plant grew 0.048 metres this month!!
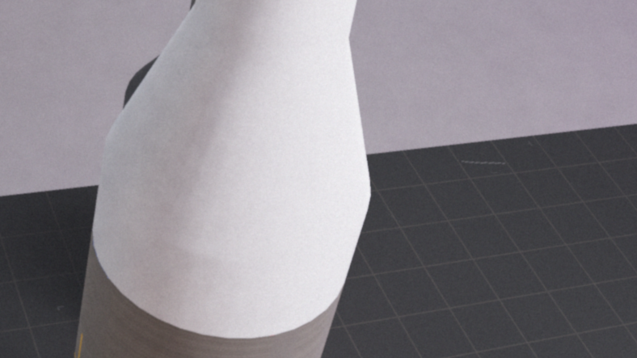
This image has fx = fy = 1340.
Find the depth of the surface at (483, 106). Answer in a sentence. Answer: Its depth is about 1.899 metres.
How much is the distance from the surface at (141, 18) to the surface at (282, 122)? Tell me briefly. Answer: ~1.655 metres
